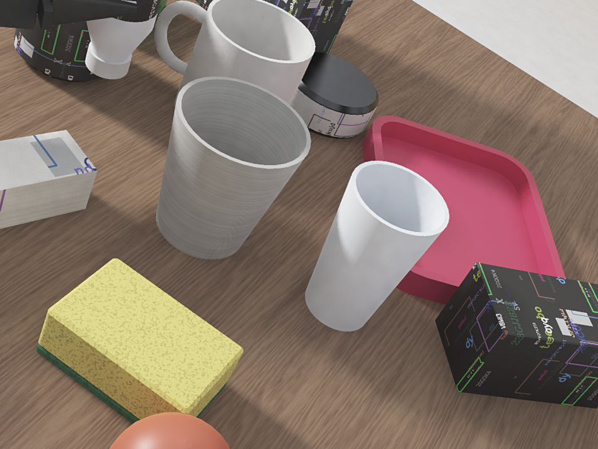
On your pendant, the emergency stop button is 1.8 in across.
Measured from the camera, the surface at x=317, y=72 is 31.2 in away.
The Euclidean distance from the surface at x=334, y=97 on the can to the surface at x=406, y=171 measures 7.4 in.
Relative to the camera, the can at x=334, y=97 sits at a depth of 30.4 in.
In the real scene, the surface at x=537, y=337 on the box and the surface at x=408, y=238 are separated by 4.5 in, point to point.
